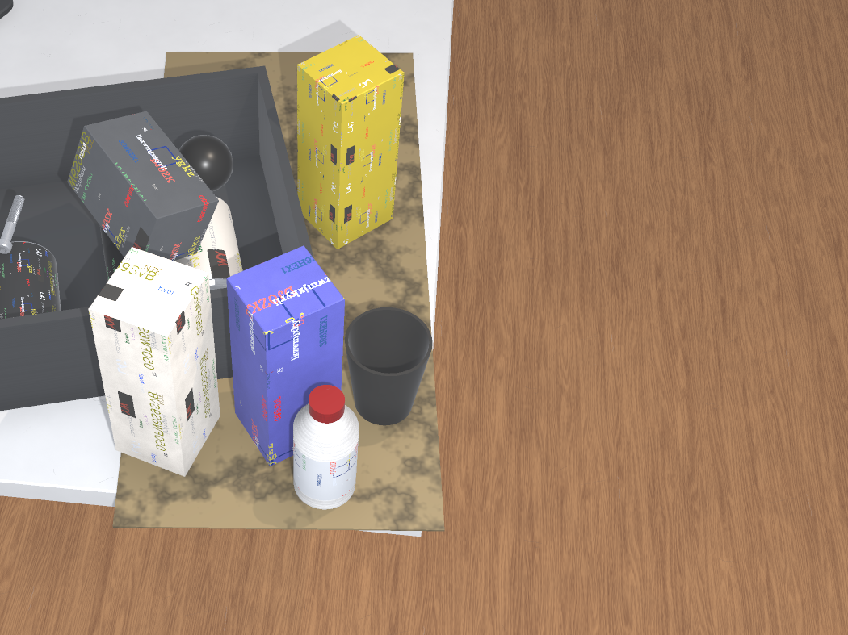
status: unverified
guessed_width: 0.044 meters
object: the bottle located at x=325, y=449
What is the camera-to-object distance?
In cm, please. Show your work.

Real span ≈ 5.3 cm
Endpoints: (293, 447), (357, 447)
Apparent span = 357 - 293 = 64 px
Focal length ≈ 1330 px
Depth = focal length · real span / apparent span = 1330 · 5.3 / 64 = 110.1 cm
